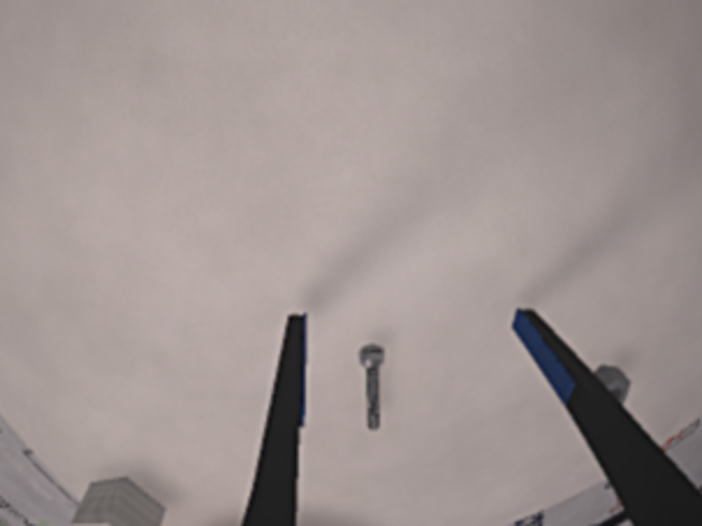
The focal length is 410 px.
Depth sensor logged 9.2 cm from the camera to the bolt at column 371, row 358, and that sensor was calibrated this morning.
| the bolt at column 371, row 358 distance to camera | 9.2 cm |
